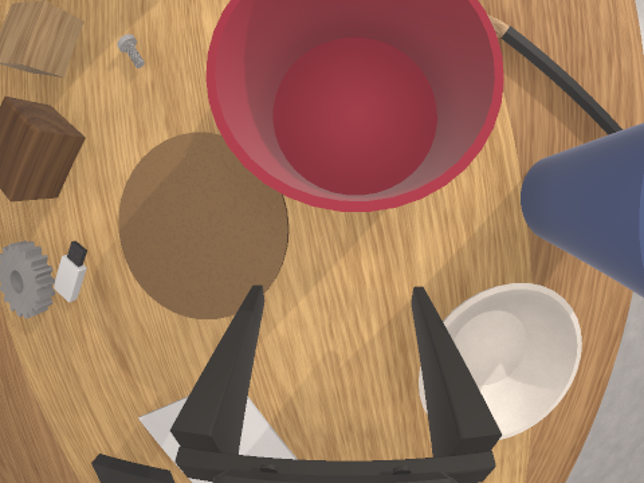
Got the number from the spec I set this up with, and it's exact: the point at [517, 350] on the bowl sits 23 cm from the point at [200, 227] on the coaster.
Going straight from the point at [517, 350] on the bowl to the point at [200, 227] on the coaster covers 23 cm.
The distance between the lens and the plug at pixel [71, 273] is 23.8 cm.
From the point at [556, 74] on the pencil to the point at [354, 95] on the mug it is 13.5 cm.
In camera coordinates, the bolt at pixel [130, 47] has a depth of 21 cm.
